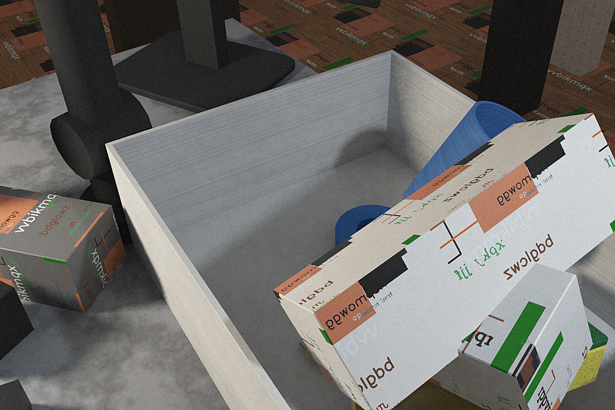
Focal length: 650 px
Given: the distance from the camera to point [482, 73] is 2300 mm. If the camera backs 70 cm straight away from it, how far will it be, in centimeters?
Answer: 300 cm
